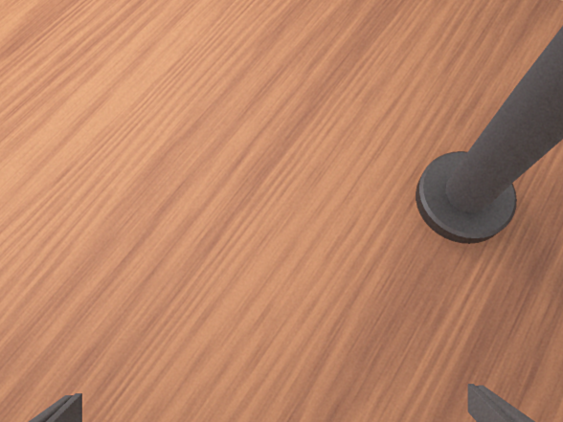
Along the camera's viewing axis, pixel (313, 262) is 15 inches out.
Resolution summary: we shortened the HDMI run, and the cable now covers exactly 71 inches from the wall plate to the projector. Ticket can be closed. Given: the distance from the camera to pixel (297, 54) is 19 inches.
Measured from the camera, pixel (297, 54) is 19 inches away.
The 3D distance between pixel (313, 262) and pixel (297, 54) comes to 10 inches.
